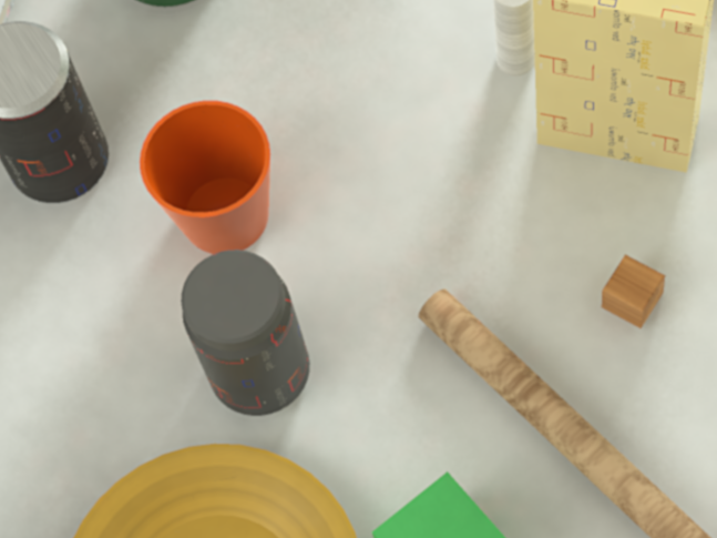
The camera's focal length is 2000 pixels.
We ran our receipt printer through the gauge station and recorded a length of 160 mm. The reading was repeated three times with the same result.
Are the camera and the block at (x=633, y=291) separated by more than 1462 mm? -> nope
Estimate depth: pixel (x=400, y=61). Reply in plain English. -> It's 1321 mm away.
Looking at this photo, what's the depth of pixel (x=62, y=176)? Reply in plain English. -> It's 1267 mm away.
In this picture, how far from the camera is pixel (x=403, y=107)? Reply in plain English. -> Close to 1307 mm.
